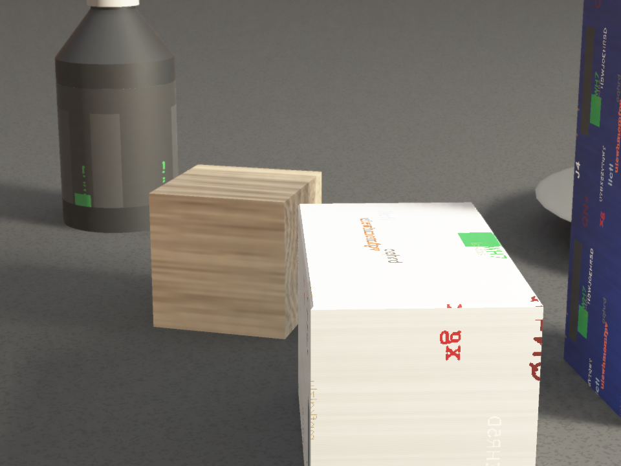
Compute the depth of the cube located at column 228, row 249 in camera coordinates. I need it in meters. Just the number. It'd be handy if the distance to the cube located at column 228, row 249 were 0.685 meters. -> 0.555
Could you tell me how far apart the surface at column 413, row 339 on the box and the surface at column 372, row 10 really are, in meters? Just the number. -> 1.756
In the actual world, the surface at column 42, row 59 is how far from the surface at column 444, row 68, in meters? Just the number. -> 0.469
